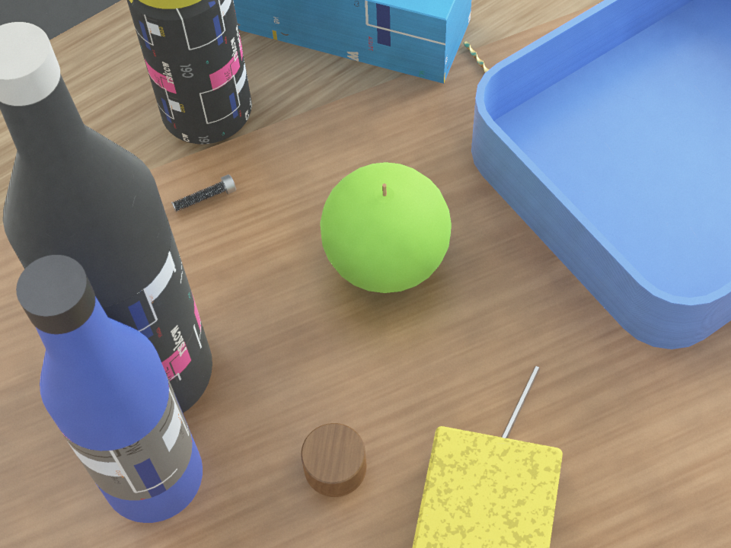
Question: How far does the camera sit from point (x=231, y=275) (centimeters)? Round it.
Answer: I'd estimate 77 cm.

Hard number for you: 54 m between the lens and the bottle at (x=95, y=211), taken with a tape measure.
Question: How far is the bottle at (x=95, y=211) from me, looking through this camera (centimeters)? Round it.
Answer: It looks closer to 54 cm, so I'd double-check that 54 m.

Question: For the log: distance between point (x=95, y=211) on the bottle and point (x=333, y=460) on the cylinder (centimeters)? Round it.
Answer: roughly 22 cm

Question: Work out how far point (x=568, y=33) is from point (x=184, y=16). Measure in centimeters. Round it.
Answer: Around 26 cm.

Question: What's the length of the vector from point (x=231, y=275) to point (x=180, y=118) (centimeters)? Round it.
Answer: roughly 11 cm

